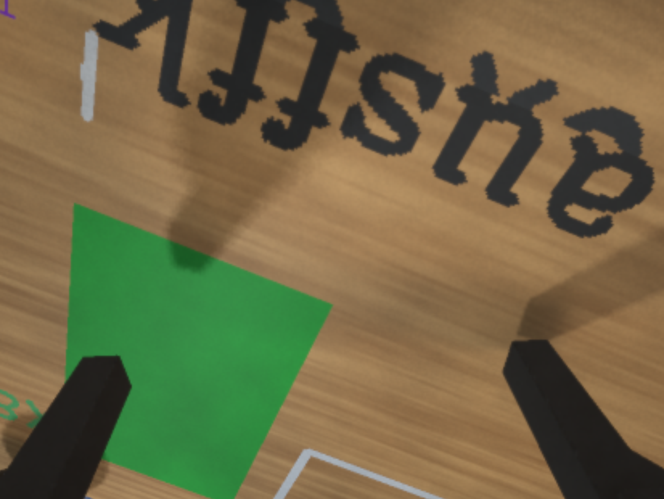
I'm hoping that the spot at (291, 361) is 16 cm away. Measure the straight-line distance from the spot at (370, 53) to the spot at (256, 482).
That's roughly 15.2 cm.
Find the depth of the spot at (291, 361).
Maybe 12.1 cm.
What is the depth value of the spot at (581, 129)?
Looks like 7.9 cm.
